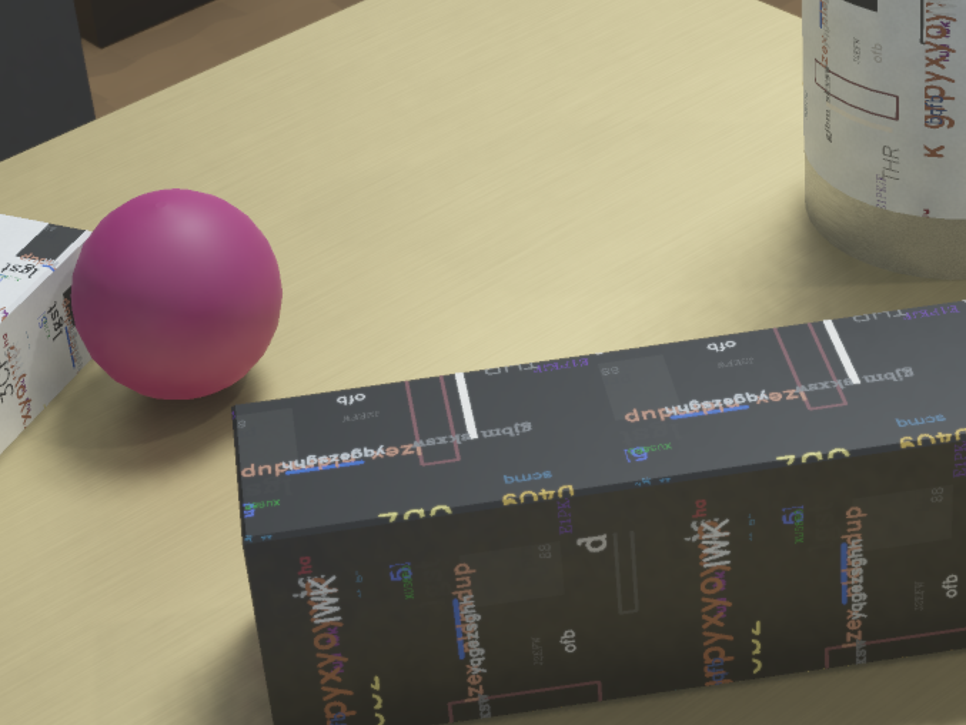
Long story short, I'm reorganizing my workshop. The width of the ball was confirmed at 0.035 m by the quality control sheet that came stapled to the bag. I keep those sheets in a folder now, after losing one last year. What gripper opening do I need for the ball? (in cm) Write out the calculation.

Actual size: about 3.5 cm (given)
Answer: 3.5 cm
